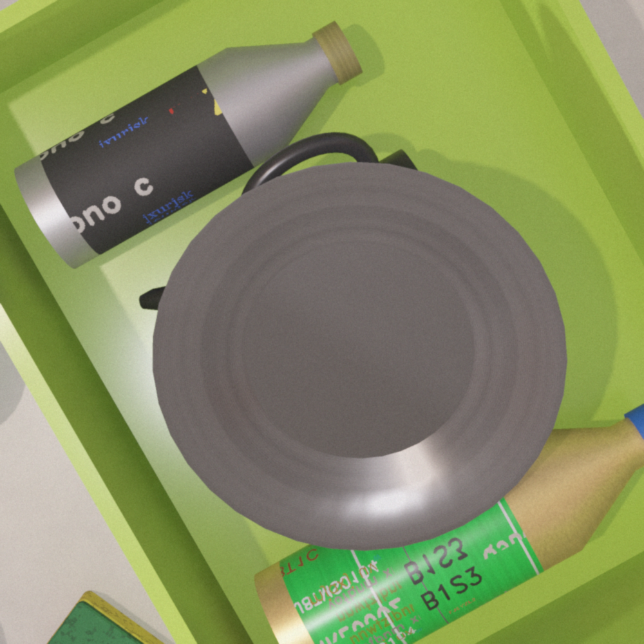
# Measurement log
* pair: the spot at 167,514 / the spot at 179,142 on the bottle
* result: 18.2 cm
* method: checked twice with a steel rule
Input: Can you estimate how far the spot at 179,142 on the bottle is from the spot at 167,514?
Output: 18.2 cm.
